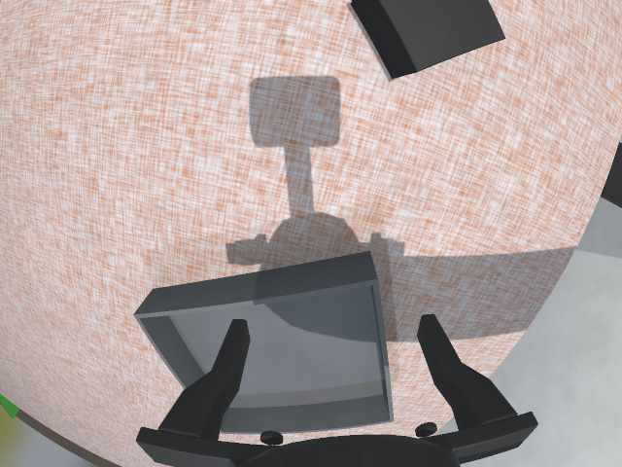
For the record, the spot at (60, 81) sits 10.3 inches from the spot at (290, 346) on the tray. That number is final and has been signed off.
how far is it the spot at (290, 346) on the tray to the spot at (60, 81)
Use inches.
10.3 inches
